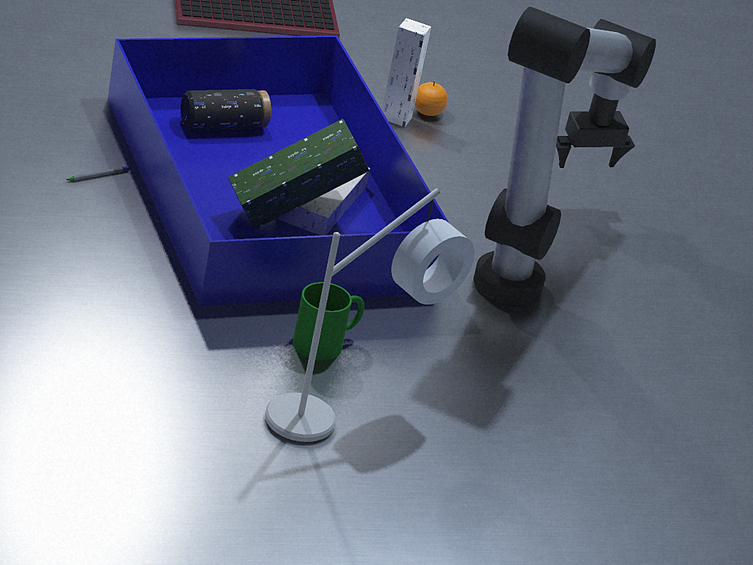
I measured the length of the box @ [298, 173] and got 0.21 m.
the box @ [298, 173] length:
0.21 m
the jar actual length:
0.15 m
